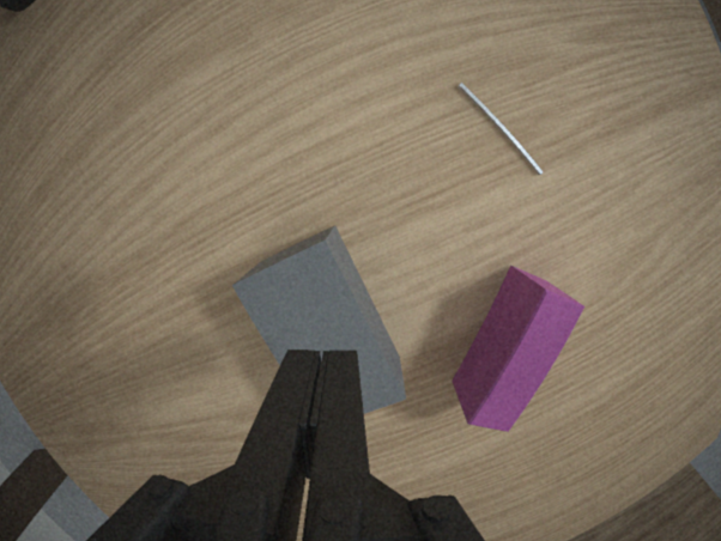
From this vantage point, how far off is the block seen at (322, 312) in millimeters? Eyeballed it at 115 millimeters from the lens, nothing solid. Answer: 129
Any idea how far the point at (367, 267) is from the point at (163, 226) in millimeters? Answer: 113
